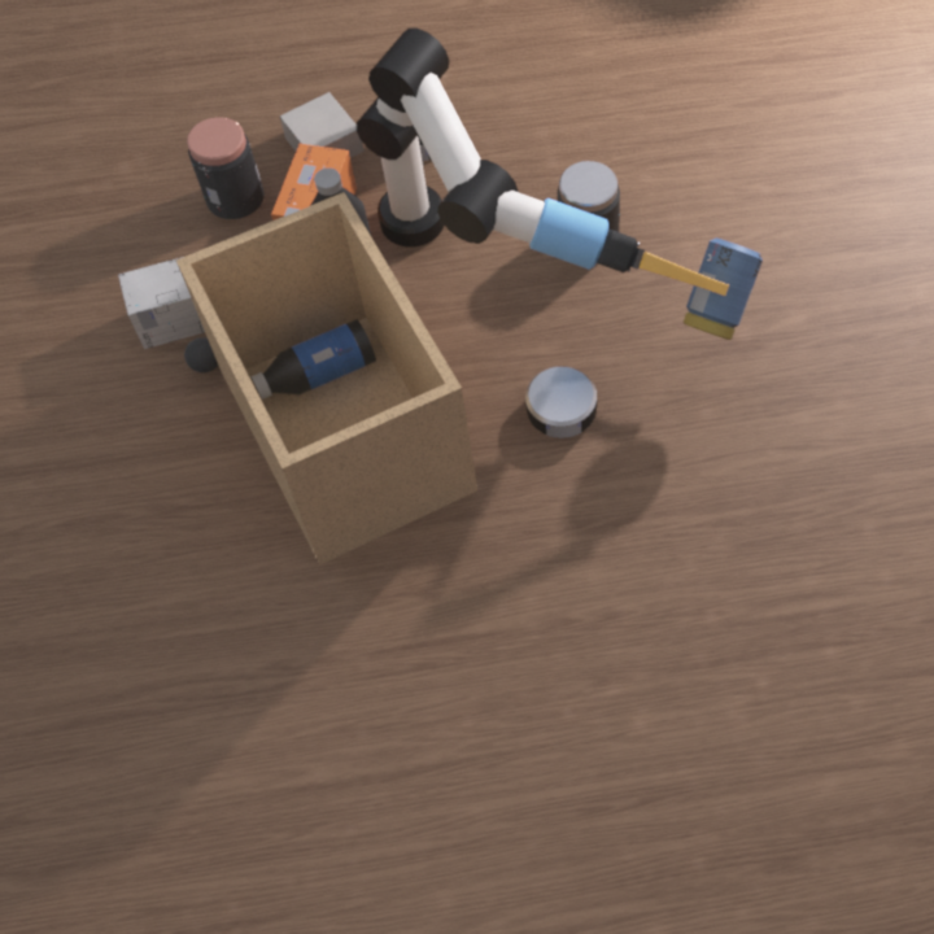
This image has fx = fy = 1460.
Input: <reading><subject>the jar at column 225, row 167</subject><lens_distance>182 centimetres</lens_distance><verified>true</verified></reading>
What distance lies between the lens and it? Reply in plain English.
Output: Depth: 182 centimetres.
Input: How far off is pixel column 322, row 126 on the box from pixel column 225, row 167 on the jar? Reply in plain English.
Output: I get 17 centimetres.
